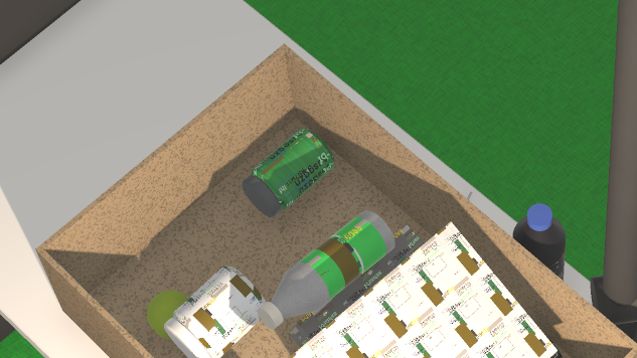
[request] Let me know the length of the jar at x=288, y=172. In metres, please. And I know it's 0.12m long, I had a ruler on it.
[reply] You said it's 0.12m.
